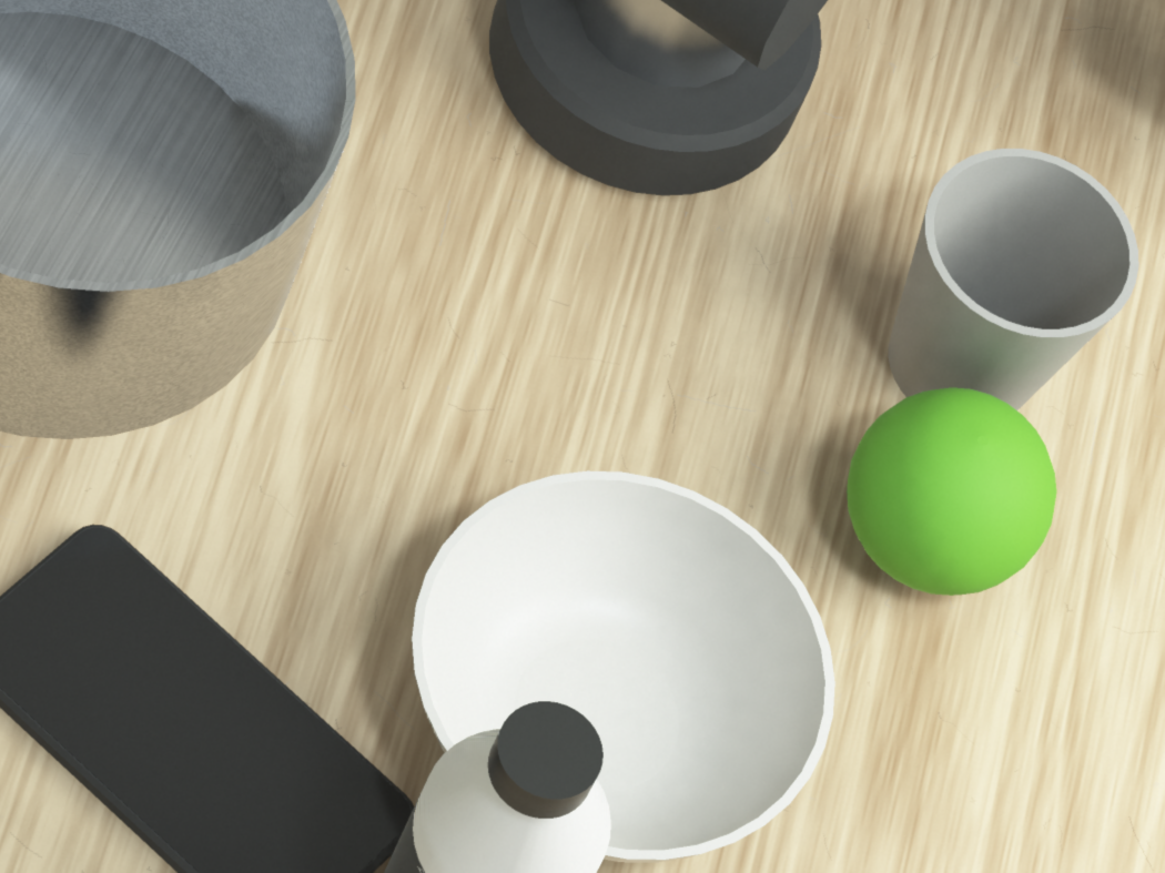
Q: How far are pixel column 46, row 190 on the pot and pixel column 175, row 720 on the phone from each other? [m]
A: Around 0.2 m, point to point.
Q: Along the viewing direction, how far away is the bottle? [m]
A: Its depth is about 1.21 m.
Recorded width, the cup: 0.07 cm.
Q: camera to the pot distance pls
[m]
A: Estimated at 1.44 m.
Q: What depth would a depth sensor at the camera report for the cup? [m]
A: 1.47 m.
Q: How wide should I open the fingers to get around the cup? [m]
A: That 0.07 cm doesn't fit this picture. I'd estimate 0.07 m.
